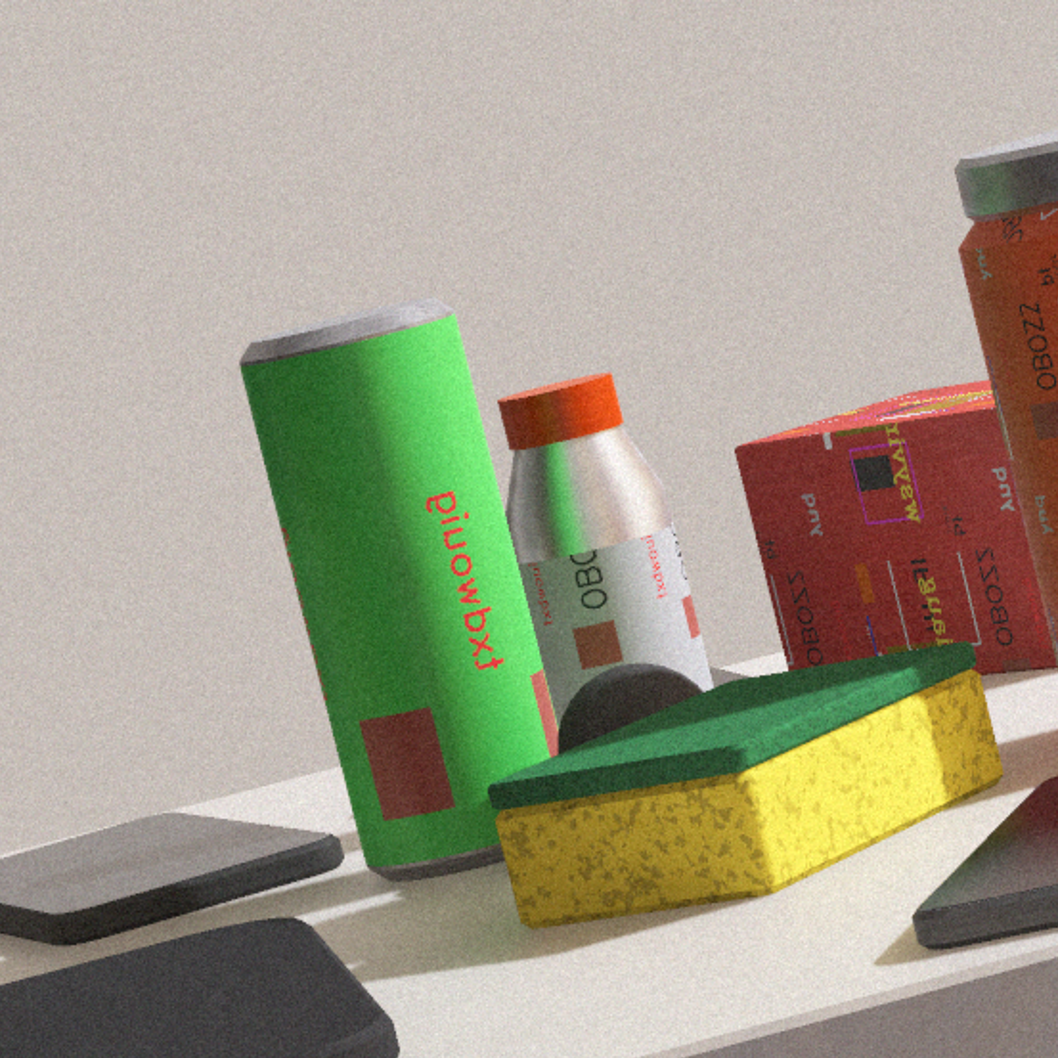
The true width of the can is 0.05 m.
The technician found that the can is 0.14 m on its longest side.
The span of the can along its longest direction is 0.14 m.
